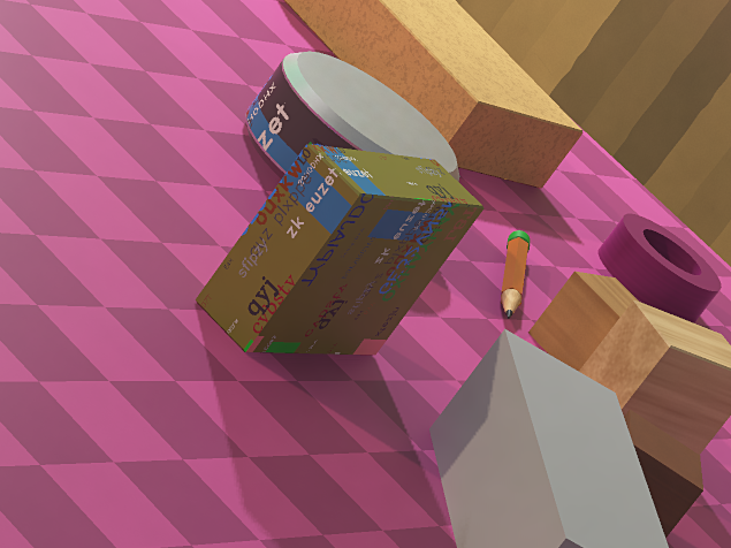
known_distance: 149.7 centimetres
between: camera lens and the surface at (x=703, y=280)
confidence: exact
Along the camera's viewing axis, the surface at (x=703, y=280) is 149.7 centimetres out.
